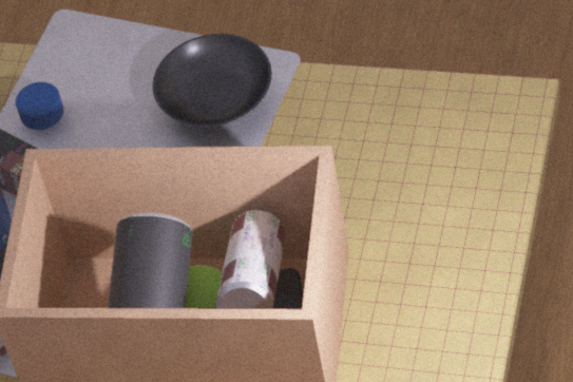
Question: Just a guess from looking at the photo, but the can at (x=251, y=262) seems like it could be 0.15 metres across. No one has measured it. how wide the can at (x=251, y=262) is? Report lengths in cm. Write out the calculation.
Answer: Depth ≈ 218.6 cm
Opposite edges: (226, 257), (279, 266)
Span in pixels = √((279 − 226)² + (266 − 257)²) = 54 px
Focal length ≈ 2300 px
Actual span = depth × span in pixels / focal length = 218.6 × 54 / 2300 = 5.1 cm
